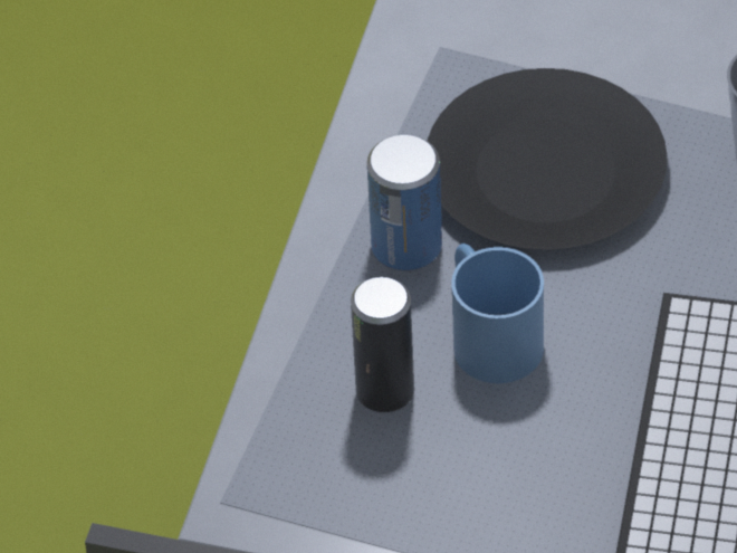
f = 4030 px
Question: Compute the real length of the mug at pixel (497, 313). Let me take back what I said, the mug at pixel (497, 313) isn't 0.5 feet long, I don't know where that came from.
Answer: 0.4 feet

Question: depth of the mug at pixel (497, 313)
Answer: 12.1 feet

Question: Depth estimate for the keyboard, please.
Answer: 11.7 feet

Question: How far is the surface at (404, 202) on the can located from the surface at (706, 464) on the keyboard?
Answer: 1.2 feet

